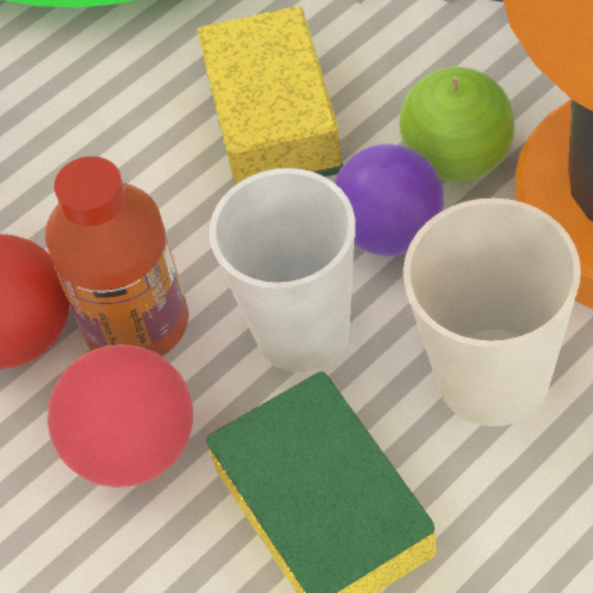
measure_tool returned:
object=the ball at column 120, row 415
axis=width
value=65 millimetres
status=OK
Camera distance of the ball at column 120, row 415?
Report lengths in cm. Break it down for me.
Actual size = 6.5 cm (from the question)
Edges: (47, 415), (192, 415)
Size in pixels = 192 - 47 = 145 px
Focal length ≈ 1740 px
Distance = focal length · actual size / size in pixels = 1740 · 6.5 / 145 = 78.0 cm
